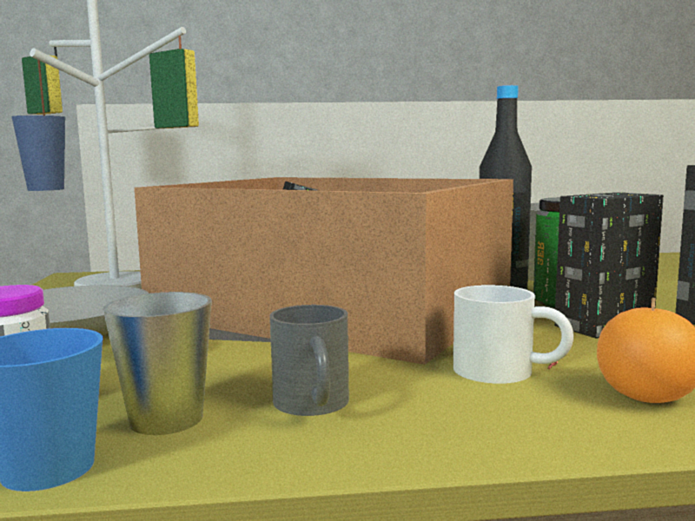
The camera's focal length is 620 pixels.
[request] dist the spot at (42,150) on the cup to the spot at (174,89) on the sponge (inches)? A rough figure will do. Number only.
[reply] 8
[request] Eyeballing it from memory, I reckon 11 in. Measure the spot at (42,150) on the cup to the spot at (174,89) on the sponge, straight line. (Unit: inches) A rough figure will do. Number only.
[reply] 8
